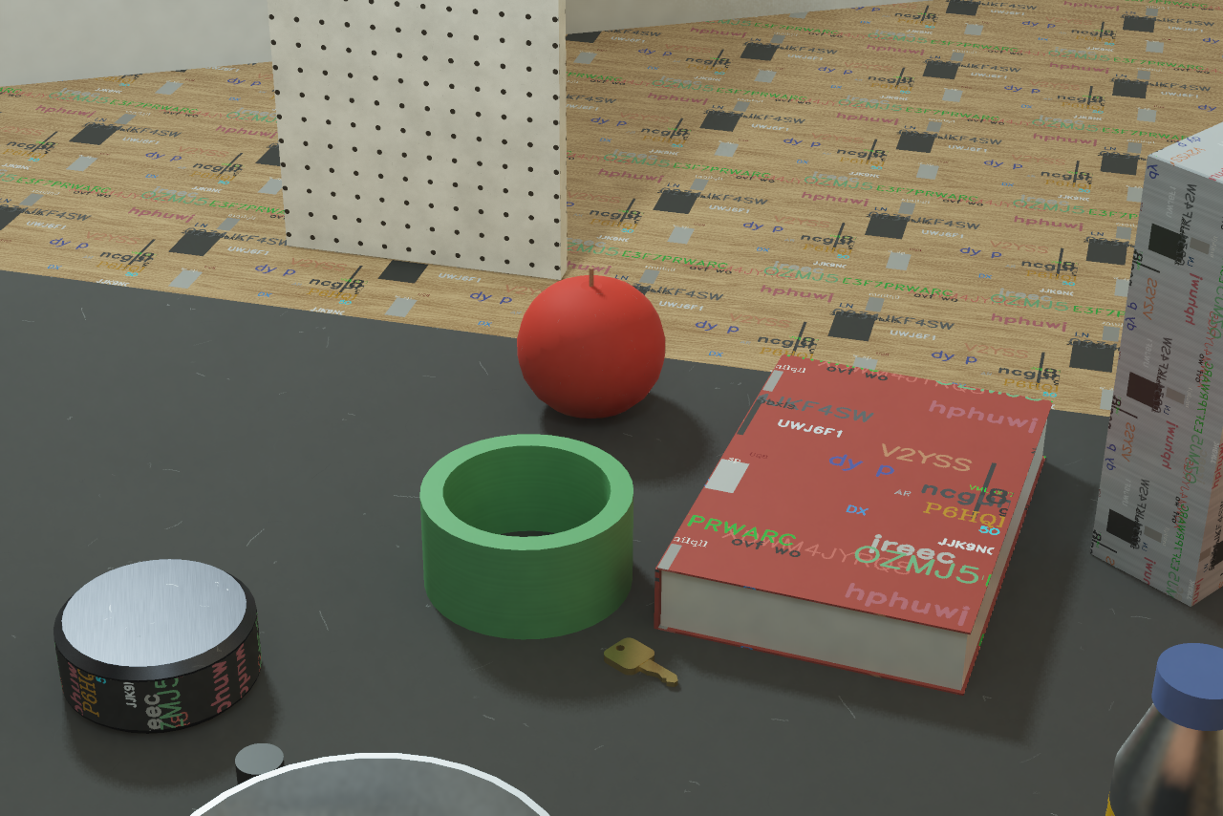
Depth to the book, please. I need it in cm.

97.1 cm.

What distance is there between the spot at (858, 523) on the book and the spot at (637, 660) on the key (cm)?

12.3 cm.

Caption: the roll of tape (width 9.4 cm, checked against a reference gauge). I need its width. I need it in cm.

9.4 cm.

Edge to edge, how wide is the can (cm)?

8.3 cm.

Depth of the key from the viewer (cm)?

93.3 cm.

